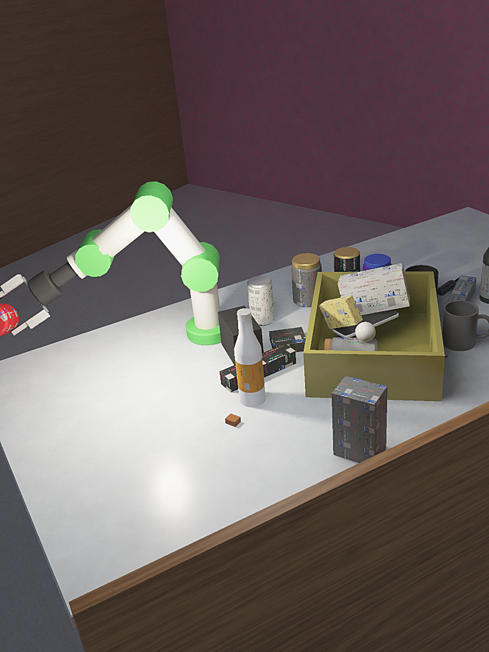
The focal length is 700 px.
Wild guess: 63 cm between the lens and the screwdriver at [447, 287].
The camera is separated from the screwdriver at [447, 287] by 195 cm.
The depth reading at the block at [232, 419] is 153 cm.
